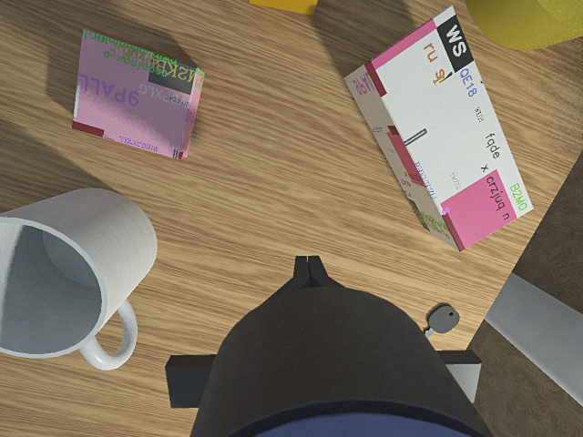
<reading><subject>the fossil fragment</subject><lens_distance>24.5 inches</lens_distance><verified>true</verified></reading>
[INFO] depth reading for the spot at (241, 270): 9.9 inches.
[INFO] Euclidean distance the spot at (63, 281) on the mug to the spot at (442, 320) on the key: 12.7 inches.
